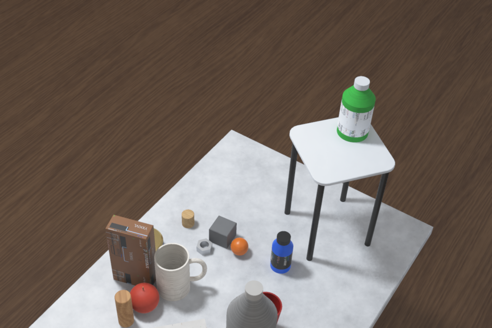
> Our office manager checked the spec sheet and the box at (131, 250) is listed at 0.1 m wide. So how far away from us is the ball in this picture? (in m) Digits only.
1.65
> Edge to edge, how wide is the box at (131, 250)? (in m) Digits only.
0.1
